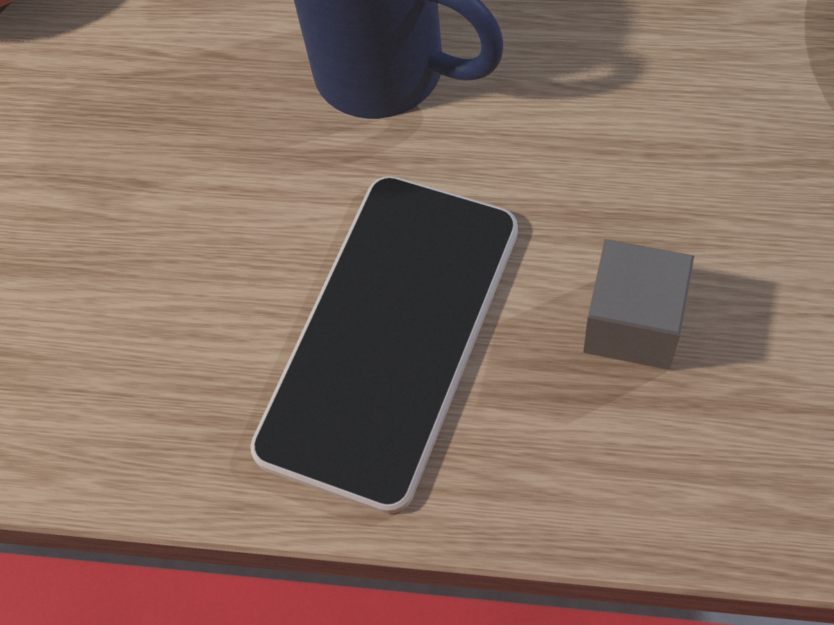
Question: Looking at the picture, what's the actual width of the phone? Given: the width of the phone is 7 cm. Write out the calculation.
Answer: Physical span = 7.0 cm, as given
No estimate is needed, so the answer is 7.0 cm.
